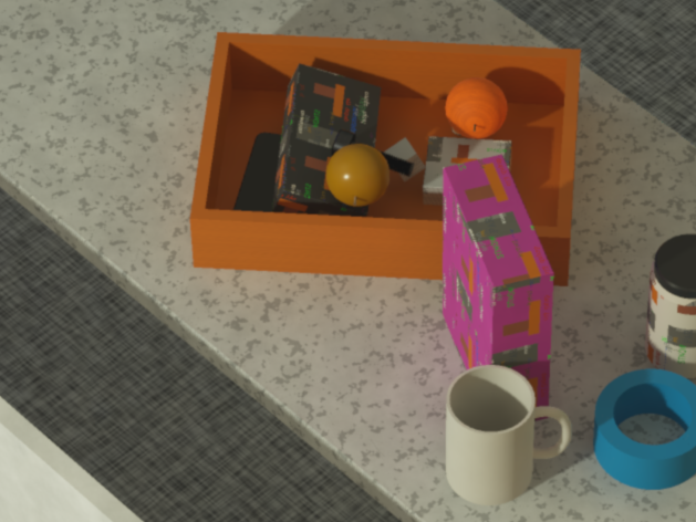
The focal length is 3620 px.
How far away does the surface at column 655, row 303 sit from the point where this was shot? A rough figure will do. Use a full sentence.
Measured from the camera, the surface at column 655, row 303 is 351 centimetres away.
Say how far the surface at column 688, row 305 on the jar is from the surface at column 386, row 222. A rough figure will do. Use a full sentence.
Going straight from the surface at column 688, row 305 on the jar to the surface at column 386, row 222 covers 33 centimetres.
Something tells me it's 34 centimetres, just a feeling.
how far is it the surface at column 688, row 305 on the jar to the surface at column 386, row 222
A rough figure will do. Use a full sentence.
Measured point to point, the surface at column 688, row 305 on the jar and the surface at column 386, row 222 are 33 centimetres apart.
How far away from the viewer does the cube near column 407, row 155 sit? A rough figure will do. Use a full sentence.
Relative to the camera, the cube near column 407, row 155 sits at a depth of 370 centimetres.
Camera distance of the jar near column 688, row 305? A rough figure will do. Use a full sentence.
The jar near column 688, row 305 is at a depth of 348 centimetres.
